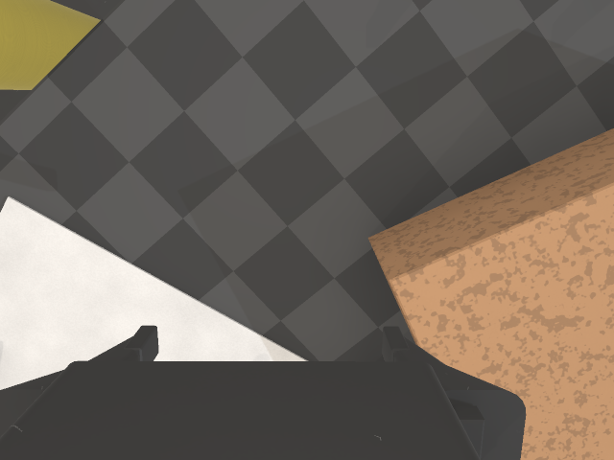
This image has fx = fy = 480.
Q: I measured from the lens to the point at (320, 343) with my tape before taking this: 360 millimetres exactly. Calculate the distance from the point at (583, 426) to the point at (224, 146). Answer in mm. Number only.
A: 281
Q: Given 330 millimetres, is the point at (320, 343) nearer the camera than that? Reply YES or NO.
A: NO
